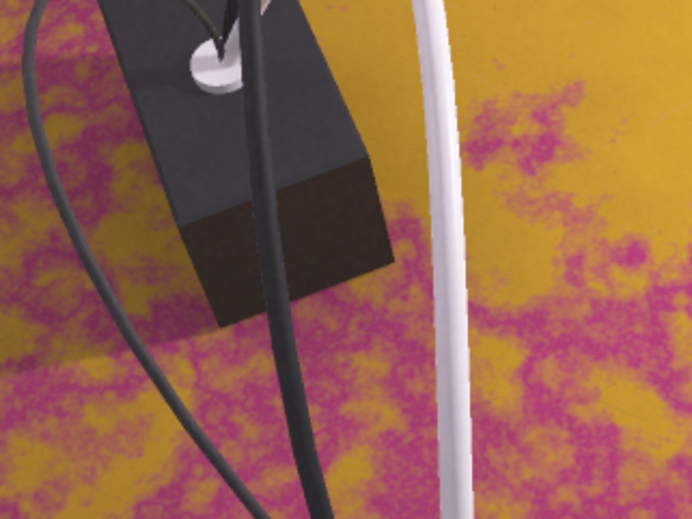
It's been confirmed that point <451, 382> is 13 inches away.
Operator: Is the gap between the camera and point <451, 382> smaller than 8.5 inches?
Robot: nope
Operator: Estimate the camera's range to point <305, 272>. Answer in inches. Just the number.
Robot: 21.8
